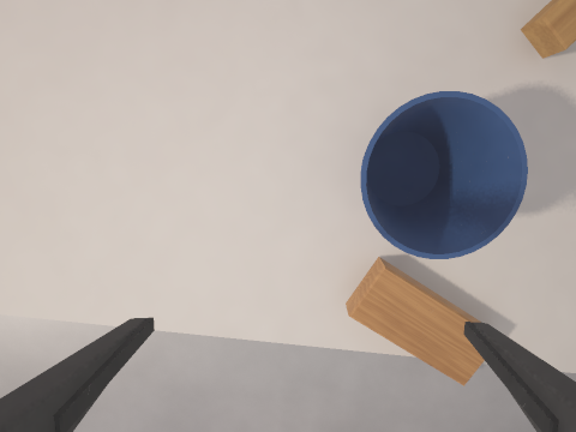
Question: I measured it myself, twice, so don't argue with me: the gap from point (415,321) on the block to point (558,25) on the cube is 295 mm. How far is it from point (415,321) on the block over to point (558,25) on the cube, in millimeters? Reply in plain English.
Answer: It comes to 295 mm.

